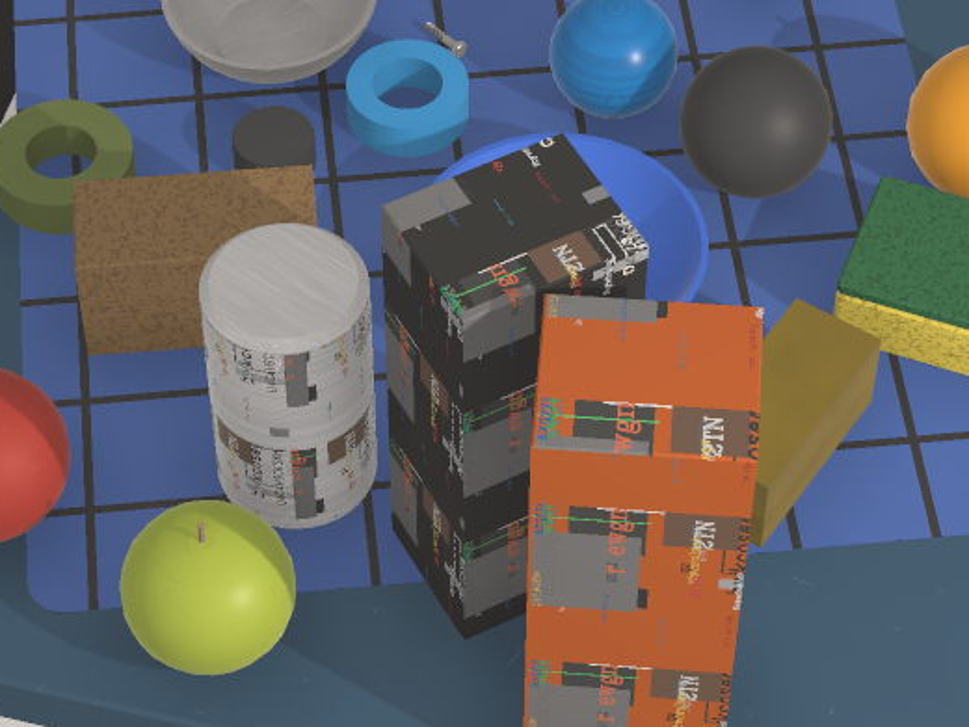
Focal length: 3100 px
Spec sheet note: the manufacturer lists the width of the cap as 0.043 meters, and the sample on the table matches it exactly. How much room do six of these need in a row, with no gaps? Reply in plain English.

It works out to 0.258 meters.

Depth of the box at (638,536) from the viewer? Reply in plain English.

The range from the camera to the box at (638,536) is 1.283 meters.

